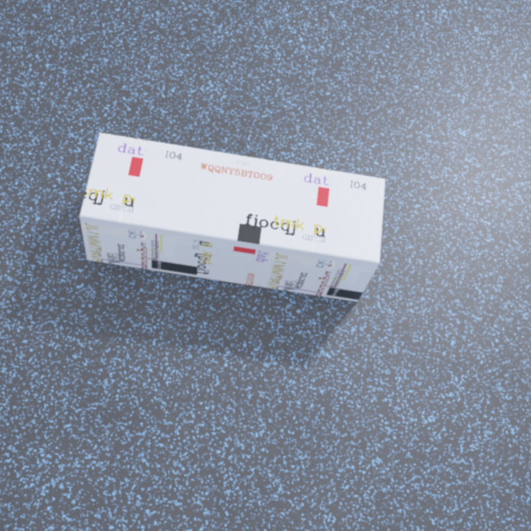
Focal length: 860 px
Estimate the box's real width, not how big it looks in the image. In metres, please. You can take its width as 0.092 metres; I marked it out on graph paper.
0.092 metres
